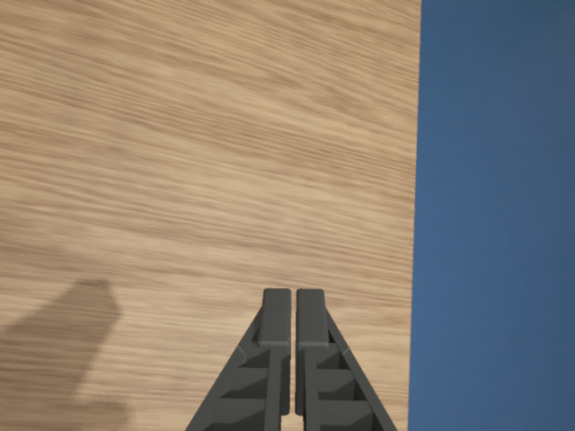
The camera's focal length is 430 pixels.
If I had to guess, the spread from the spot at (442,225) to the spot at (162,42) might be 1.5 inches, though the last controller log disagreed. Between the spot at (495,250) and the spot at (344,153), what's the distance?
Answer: approx. 54.3 inches
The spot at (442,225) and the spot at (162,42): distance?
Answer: approx. 51.7 inches
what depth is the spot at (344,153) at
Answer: approx. 11.5 inches
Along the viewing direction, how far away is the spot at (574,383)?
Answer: approx. 58.5 inches
